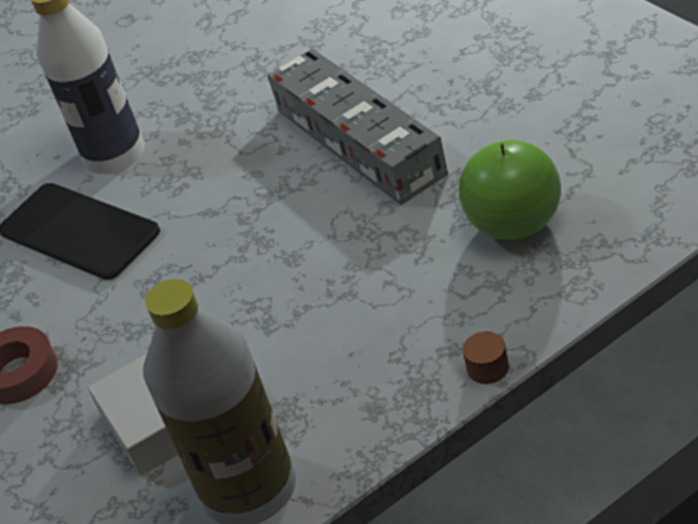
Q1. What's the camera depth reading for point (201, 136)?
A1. 131.1 cm

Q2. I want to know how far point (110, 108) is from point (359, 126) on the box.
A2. 22 cm

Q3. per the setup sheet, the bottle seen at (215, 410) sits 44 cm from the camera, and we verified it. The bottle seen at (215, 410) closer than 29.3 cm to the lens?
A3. no

